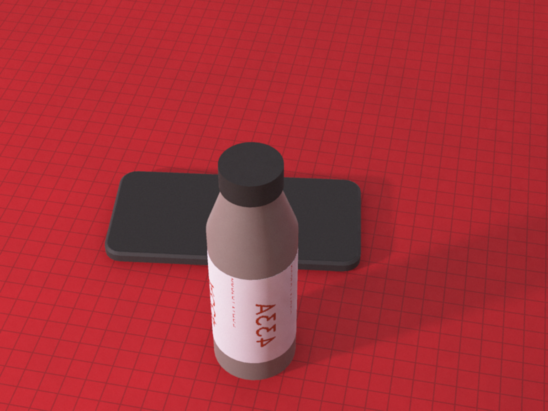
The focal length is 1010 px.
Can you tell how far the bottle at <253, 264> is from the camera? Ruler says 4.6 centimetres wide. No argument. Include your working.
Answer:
True size = 4.6 cm (your figure)
Opposite edges: (208, 260), (297, 260)
Size in the image = 297 - 208 = 89 px
Depth = focal length * true size / size in the image = 1010 * 4.6 / 89 = 52.2 cm
